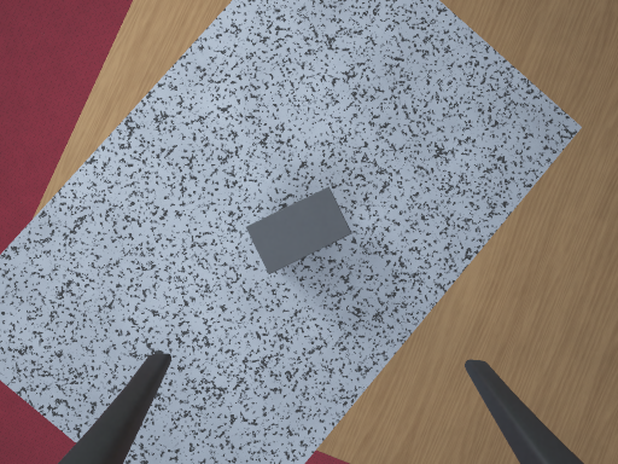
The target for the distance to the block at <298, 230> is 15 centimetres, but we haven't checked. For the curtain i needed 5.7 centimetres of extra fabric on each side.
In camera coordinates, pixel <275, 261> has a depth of 21.8 centimetres.
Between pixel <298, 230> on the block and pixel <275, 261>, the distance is 2.8 centimetres.
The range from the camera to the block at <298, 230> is 21.9 centimetres.
